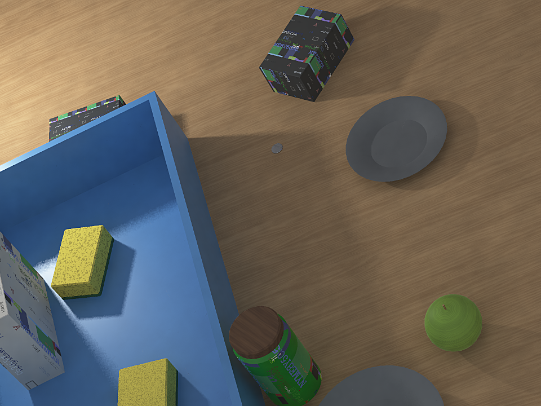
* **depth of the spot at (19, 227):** 2.4 m
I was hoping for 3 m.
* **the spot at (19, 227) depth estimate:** 2.4 m
